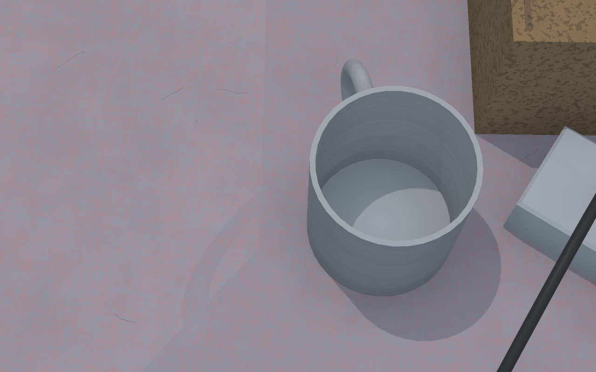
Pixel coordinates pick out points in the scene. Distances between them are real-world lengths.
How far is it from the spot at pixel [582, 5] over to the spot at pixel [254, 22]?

8.5 inches

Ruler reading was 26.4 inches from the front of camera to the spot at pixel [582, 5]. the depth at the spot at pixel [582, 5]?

26.4 inches

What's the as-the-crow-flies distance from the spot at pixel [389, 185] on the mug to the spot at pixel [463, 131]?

3.8 inches

